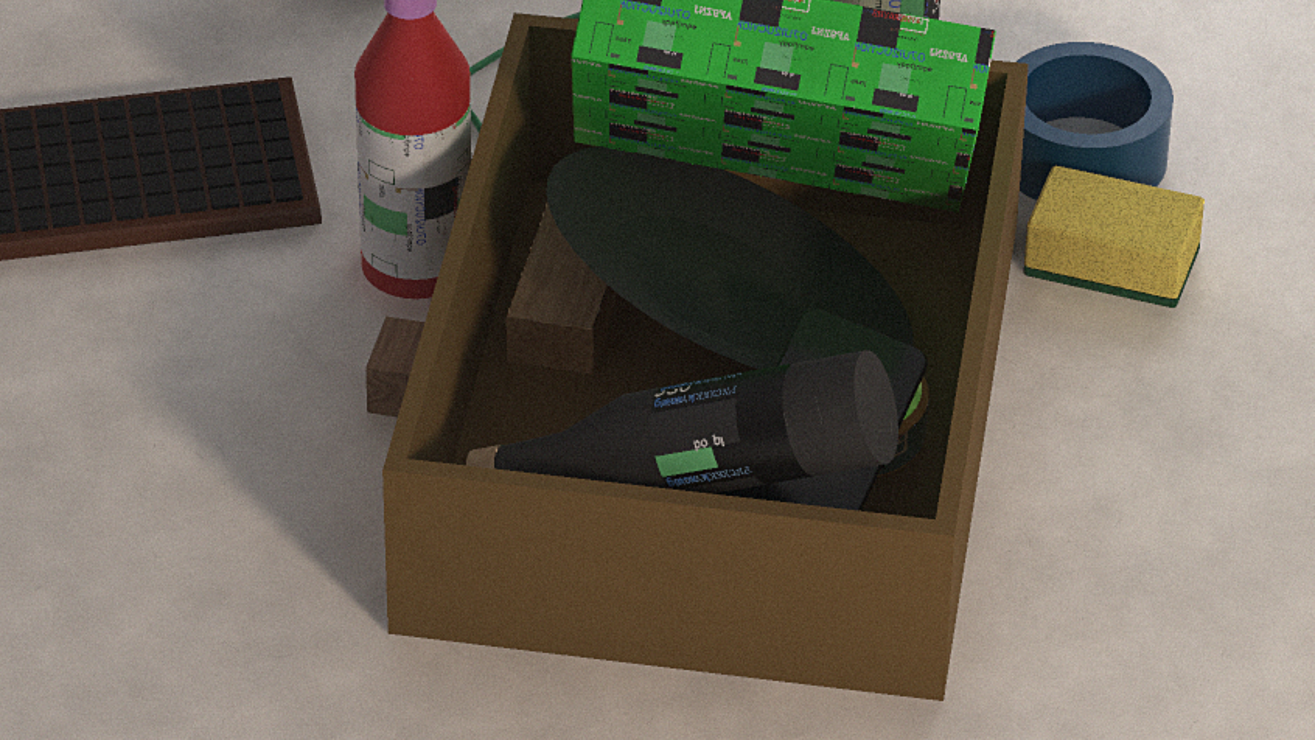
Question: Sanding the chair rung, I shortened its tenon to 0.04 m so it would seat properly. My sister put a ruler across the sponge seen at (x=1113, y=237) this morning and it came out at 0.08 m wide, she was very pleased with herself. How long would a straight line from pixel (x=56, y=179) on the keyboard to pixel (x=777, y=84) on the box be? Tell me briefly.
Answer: I get 0.59 m.

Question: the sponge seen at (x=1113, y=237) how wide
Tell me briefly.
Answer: You said it's 0.08 m.

